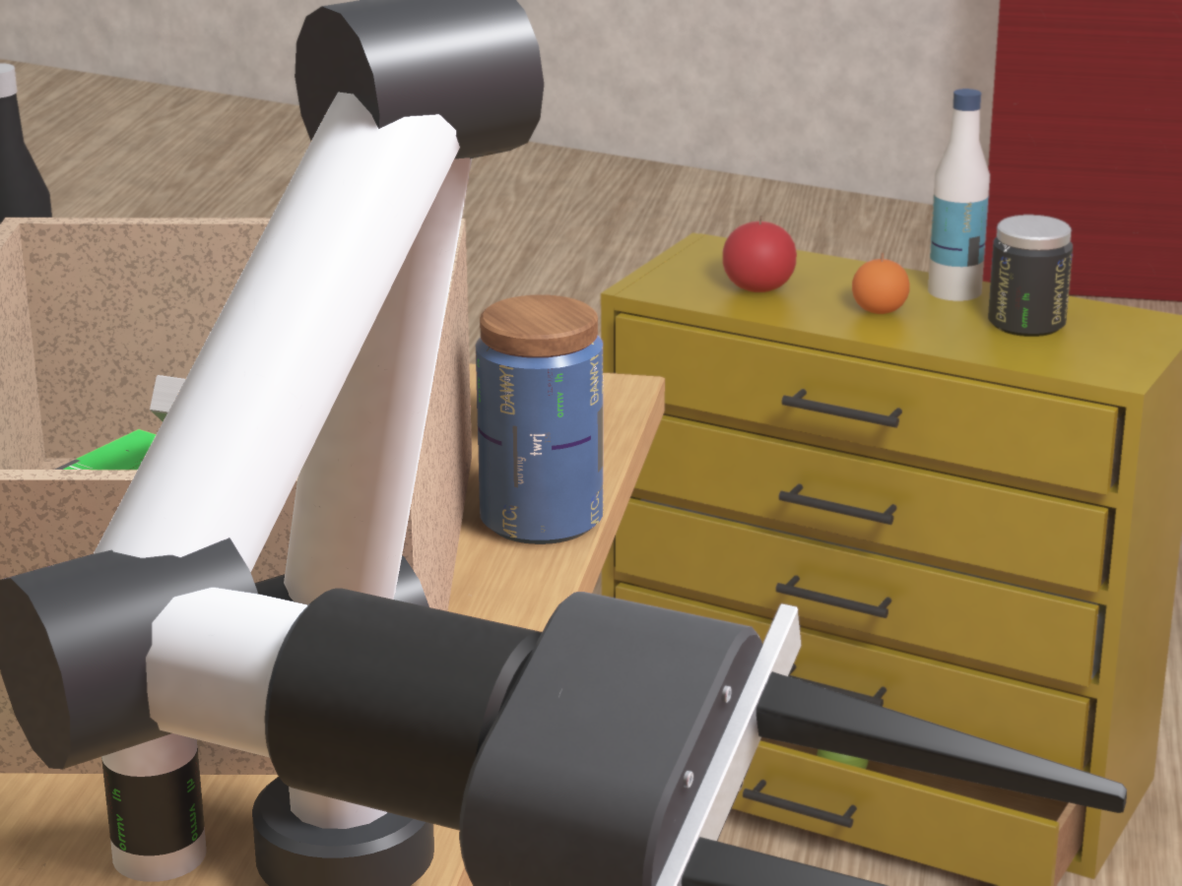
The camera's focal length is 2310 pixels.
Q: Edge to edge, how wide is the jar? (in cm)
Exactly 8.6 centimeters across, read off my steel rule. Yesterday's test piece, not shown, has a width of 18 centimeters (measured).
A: According to the information above, 8.6 centimeters.
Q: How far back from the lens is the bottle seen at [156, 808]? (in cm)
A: 123.6 centimeters from the camera.
